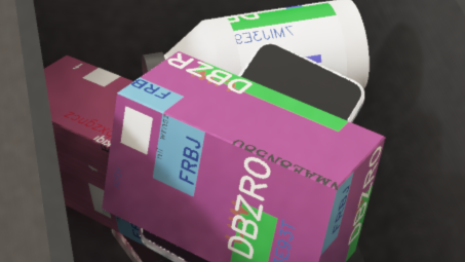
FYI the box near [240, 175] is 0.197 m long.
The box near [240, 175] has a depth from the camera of 0.844 m.
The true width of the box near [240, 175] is 0.132 m.
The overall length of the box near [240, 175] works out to 0.197 m.
